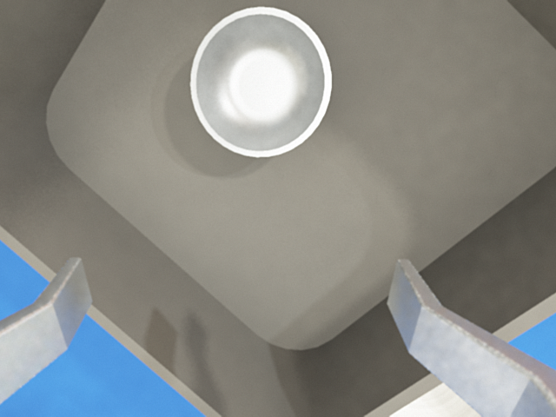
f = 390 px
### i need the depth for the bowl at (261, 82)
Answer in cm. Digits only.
23.5

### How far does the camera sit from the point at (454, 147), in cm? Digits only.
23.8

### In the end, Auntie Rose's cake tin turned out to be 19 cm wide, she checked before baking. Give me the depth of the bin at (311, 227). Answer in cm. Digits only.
26.4

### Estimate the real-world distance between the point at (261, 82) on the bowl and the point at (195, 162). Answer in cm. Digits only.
7

